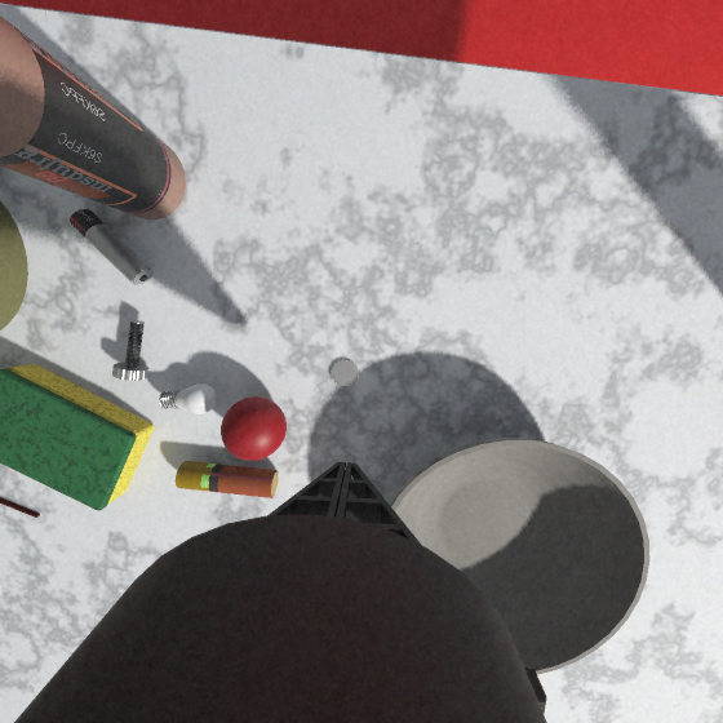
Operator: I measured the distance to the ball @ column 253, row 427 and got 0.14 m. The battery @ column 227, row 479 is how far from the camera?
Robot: The z-distance from the camera to the battery @ column 227, row 479 is 0.161 m.
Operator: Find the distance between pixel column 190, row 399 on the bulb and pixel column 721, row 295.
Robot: A straight line from pixel column 190, row 399 on the bulb to pixel column 721, row 295 would be 0.252 m long.
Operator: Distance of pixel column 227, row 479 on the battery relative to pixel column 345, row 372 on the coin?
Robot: Between pixel column 345, row 372 on the coin and pixel column 227, row 479 on the battery, the distance is 0.079 m.
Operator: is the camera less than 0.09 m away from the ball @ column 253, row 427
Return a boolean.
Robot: False
